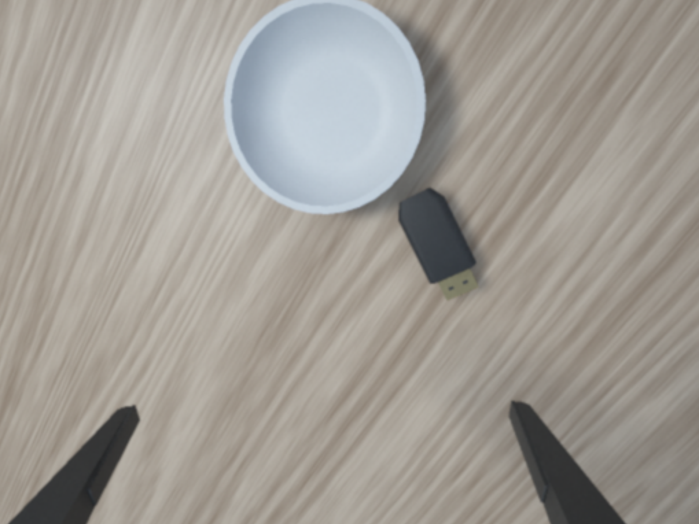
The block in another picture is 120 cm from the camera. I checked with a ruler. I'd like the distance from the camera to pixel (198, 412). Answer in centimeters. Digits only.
24.9

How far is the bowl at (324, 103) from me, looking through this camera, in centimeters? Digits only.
19.7

